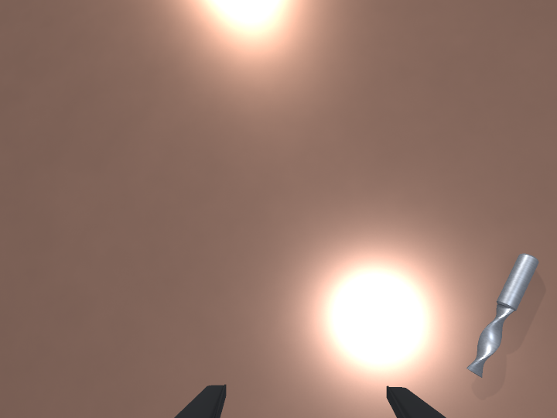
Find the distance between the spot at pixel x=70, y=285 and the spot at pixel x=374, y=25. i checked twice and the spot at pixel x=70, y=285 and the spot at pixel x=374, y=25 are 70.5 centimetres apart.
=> 70.5 centimetres
